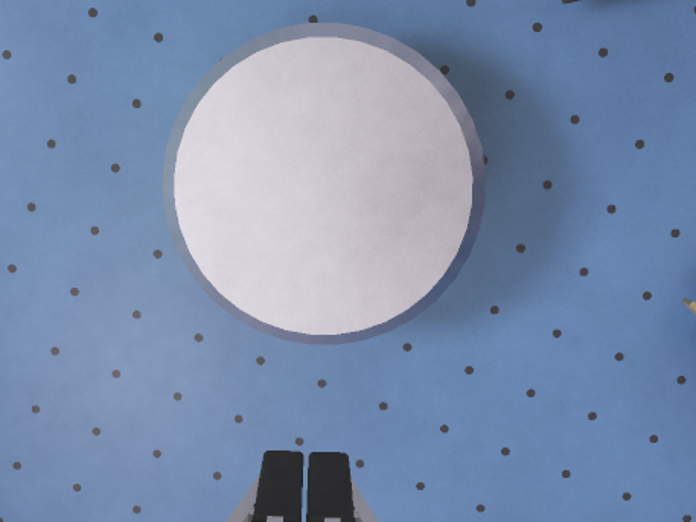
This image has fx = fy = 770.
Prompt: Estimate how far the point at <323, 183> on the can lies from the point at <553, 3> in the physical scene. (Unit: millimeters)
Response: Straight line: 89 millimetres.

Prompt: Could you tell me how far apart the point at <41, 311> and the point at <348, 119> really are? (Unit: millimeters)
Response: Straight line: 119 millimetres.

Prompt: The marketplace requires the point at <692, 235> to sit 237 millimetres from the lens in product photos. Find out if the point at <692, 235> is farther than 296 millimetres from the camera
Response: No

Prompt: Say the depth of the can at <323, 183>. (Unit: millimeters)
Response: Estimated at 197 millimetres.

